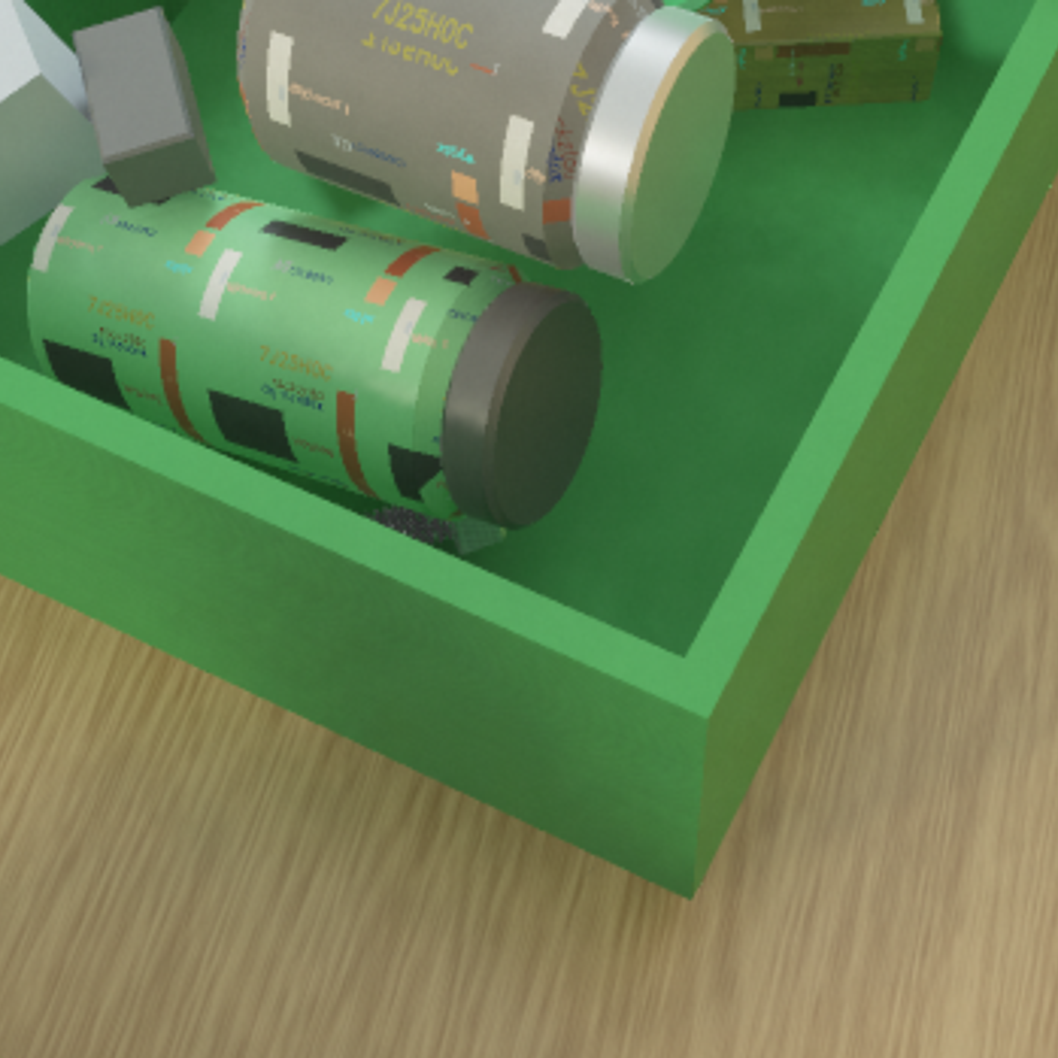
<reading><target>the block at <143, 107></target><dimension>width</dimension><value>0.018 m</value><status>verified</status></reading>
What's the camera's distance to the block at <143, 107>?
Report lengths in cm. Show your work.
Real size ≈ 1.8 cm (from the question)
Edge pixels: (94, 121), (191, 95)
Apparent size = √((191 - 94)² + (121 - 95)²) = 100 px
Focal length ≈ 1640 px
Depth = focal length × real size / apparent size = 1640 × 1.8 / 100 = 29.5 cm
